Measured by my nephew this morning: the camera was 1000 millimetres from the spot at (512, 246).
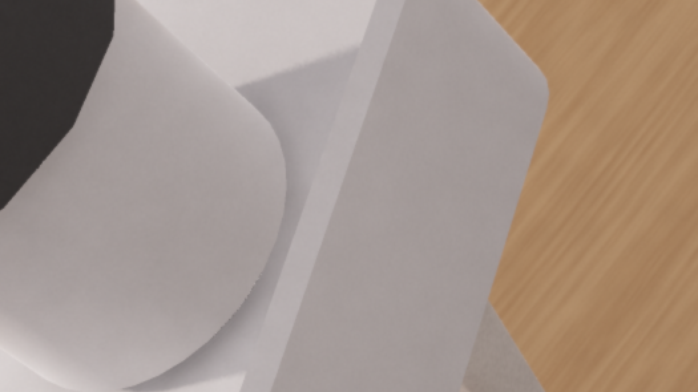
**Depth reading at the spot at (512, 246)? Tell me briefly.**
Depth: 1000 millimetres.

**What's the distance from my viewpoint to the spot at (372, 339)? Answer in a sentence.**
The camera is 383 millimetres from the spot at (372, 339).

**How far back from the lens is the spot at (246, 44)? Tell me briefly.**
401 millimetres from the camera.

